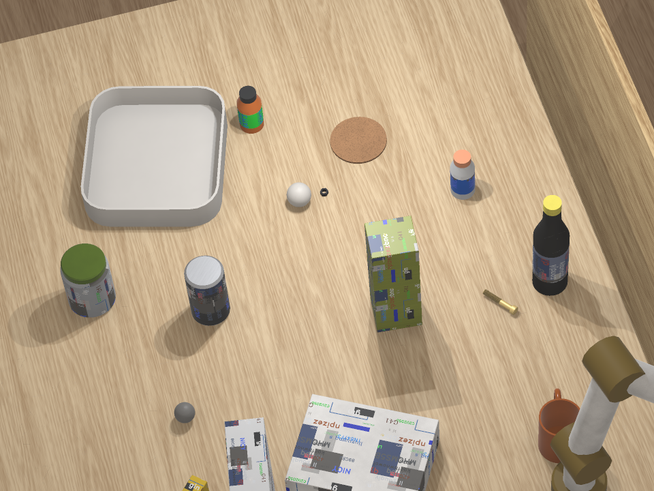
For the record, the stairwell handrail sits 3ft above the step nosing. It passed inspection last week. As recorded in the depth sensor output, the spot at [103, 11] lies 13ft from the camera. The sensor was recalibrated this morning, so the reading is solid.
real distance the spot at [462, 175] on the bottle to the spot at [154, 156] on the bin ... 1.3ft
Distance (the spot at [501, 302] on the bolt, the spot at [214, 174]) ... 1.3ft
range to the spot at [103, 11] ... 13ft
